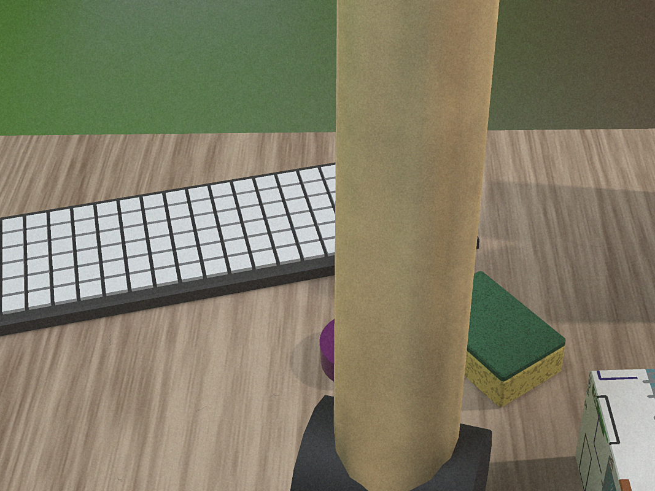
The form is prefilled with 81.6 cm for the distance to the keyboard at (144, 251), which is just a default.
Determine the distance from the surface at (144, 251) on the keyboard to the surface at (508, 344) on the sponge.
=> That's roughly 29.7 cm.
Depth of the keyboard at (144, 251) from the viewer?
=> Maybe 85 cm.
